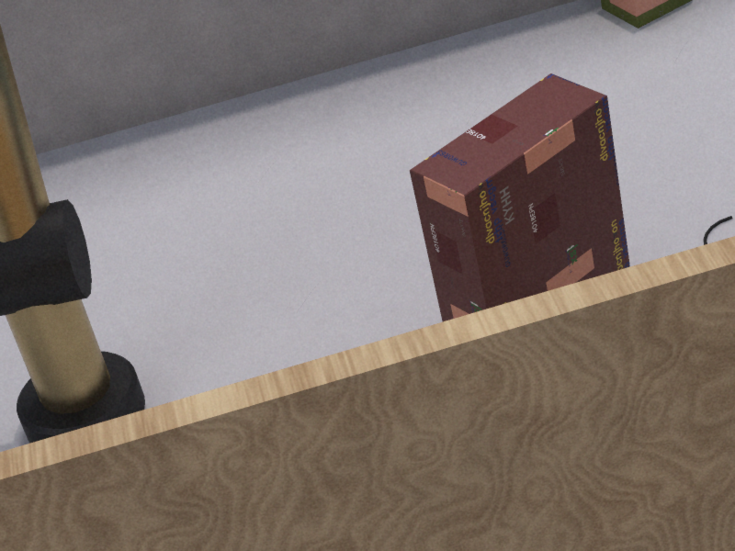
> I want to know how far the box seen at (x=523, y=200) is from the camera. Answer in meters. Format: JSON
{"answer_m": 1.432}
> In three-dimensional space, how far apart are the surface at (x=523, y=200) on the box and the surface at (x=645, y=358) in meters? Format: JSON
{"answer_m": 0.526}
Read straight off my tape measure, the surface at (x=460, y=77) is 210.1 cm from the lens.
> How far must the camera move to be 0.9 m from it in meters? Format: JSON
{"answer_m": 1.201}
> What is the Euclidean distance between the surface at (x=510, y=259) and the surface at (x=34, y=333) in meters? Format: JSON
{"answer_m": 0.433}
